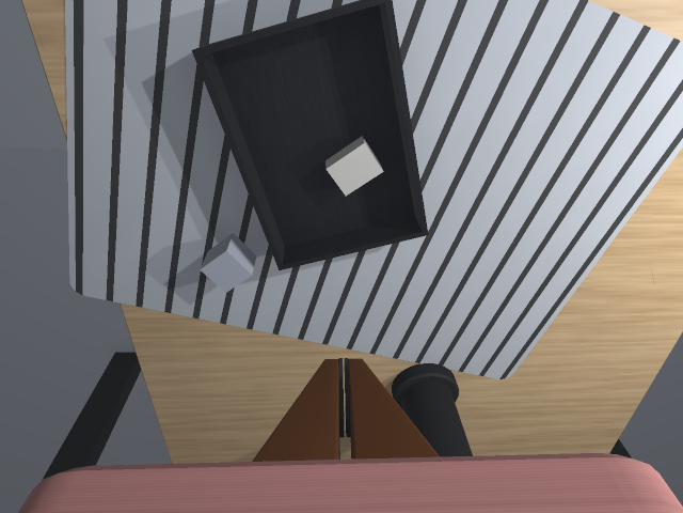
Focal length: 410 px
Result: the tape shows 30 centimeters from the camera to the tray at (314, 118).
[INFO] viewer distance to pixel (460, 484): 6.6 centimeters
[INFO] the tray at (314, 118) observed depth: 30 centimeters
